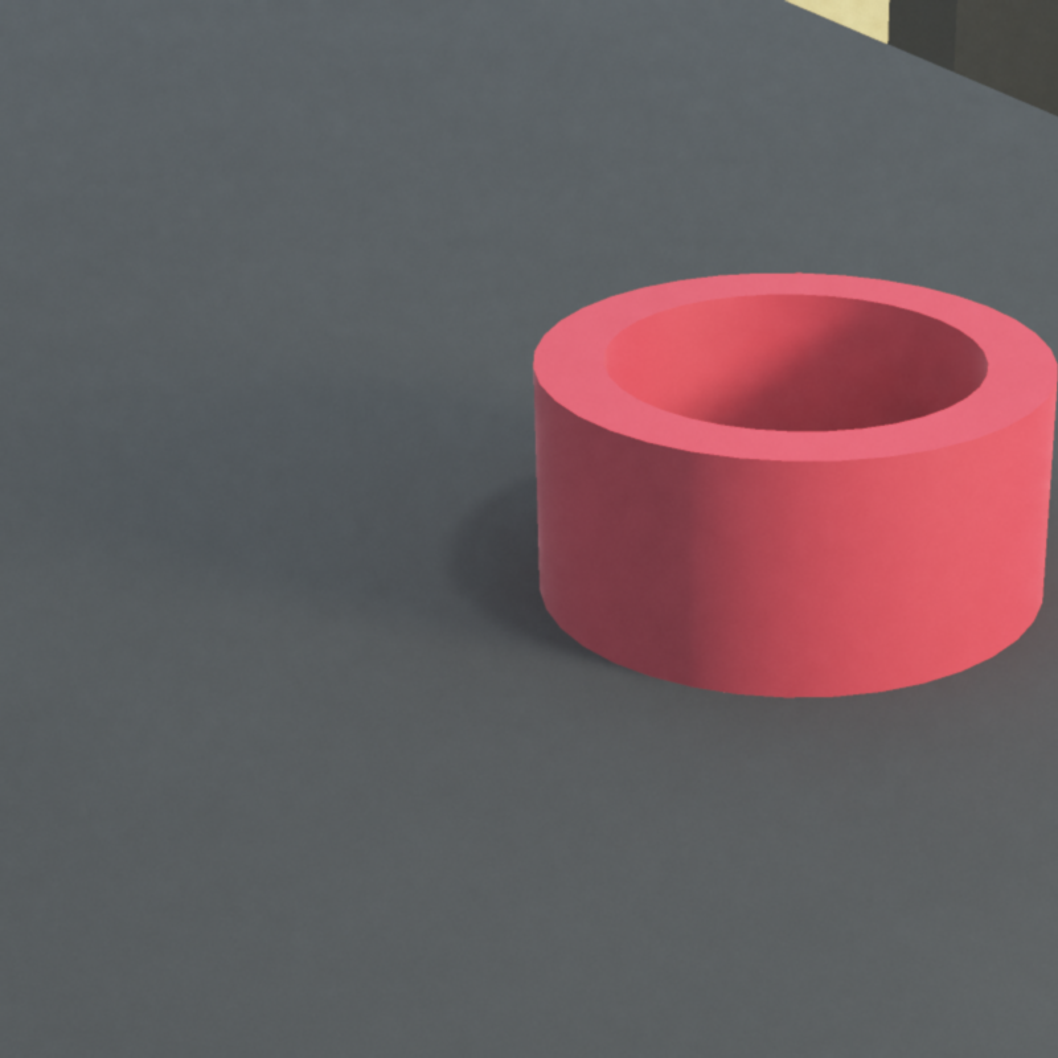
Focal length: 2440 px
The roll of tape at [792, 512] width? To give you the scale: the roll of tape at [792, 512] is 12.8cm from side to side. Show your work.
Actual size = 12.8 cm (from the question)
Answer: 12.8 cm
